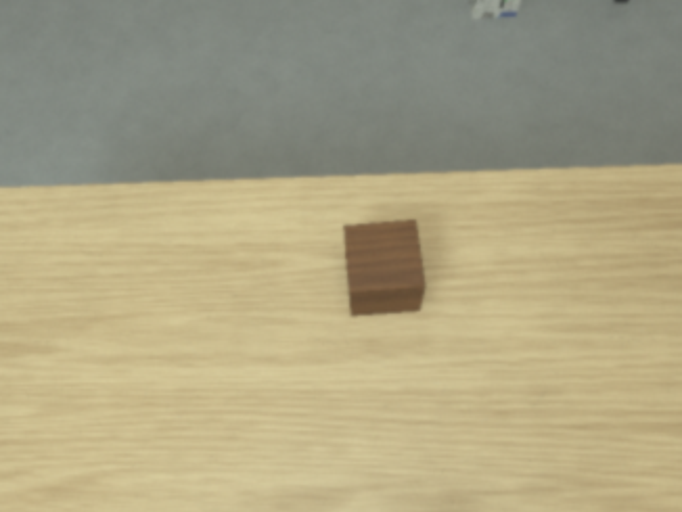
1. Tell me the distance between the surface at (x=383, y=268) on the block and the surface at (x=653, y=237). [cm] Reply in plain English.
Roughly 19.3 cm in a straight line.
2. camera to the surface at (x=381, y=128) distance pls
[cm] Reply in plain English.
Maybe 162.1 cm.
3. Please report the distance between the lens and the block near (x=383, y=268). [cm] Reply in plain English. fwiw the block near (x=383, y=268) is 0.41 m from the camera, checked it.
It's 41 cm away.
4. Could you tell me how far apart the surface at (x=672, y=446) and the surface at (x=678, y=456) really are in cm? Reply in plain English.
I get 0.6 cm.
